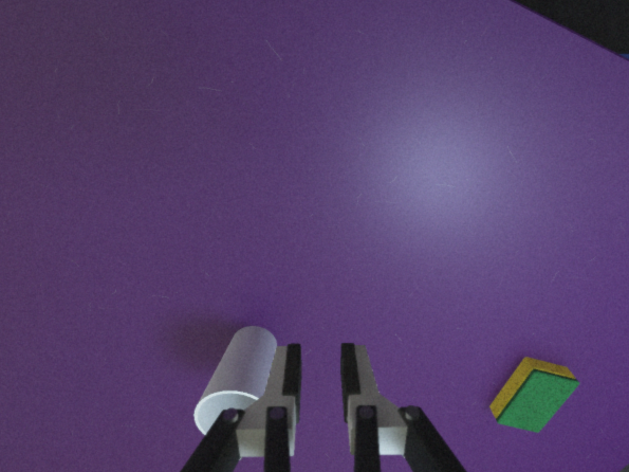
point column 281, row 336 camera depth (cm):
42.2
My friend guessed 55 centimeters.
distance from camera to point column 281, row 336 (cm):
42.2
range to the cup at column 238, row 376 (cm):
33.7
